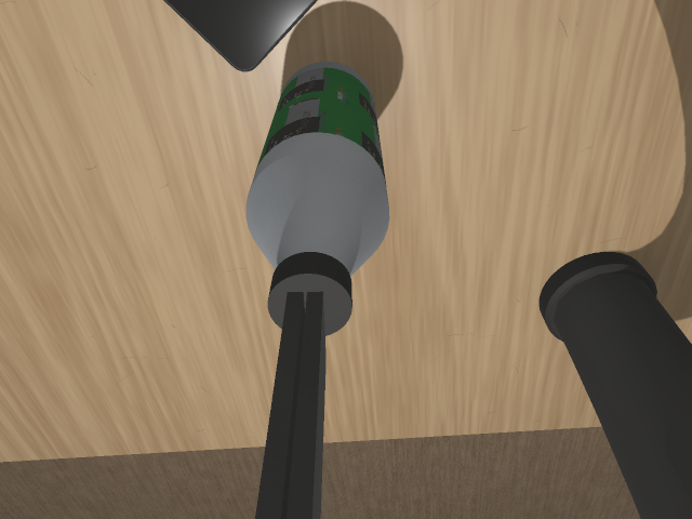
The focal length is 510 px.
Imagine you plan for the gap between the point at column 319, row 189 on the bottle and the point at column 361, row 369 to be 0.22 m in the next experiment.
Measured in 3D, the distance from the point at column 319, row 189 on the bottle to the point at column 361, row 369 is 0.32 m.
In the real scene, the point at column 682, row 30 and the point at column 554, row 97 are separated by 0.08 m, point to point.
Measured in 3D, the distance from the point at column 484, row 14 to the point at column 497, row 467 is 2.02 m.
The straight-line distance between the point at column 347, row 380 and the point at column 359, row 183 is 0.33 m.
